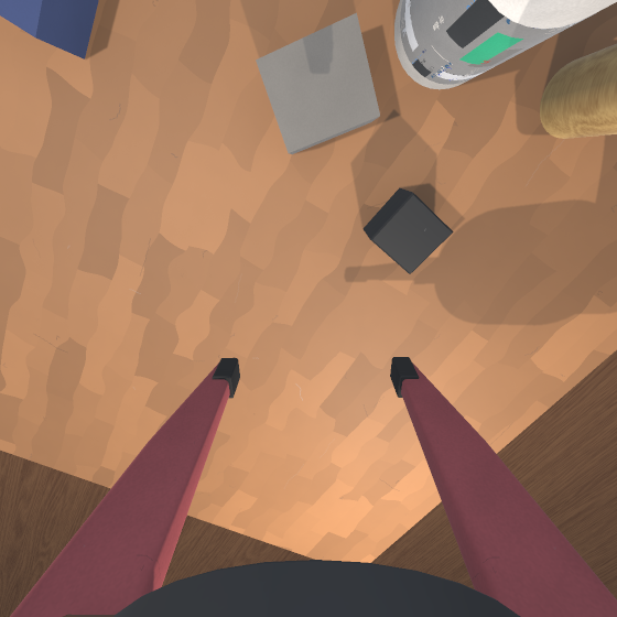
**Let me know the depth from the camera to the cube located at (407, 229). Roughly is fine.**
approx. 0.2 meters

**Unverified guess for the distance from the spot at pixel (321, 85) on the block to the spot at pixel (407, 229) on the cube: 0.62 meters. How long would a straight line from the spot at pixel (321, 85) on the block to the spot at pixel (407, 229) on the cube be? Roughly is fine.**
approx. 0.09 meters

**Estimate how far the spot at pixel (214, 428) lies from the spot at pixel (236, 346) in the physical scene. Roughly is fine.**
approx. 0.18 meters

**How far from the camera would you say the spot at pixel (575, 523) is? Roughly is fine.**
approx. 1.58 meters

